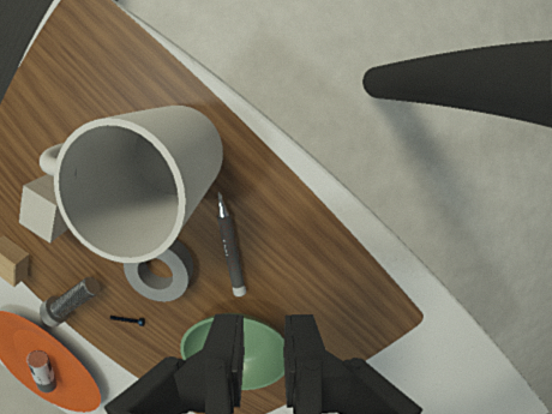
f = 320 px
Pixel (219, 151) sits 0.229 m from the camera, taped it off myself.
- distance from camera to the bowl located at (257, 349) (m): 0.314
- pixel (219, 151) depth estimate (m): 0.229
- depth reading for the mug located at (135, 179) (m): 0.232
